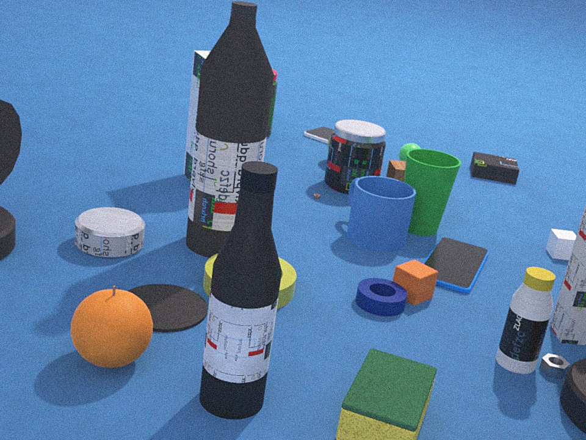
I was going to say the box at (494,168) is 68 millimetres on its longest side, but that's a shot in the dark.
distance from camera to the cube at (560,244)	1137 millimetres
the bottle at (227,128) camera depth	934 millimetres
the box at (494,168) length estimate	85 millimetres
